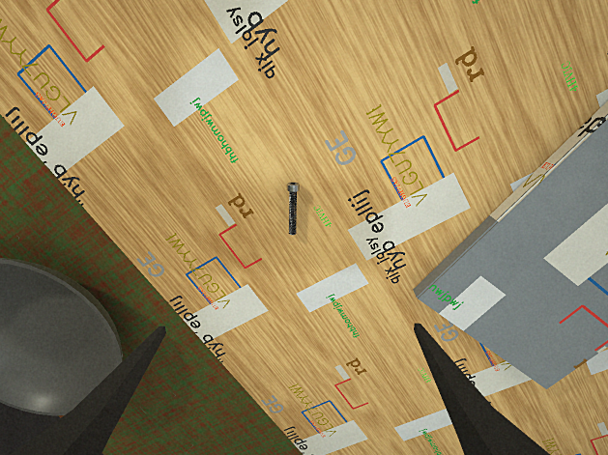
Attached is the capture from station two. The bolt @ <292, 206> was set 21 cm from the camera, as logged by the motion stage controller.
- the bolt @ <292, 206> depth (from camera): 21 cm
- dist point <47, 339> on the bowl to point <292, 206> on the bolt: 22.4 cm
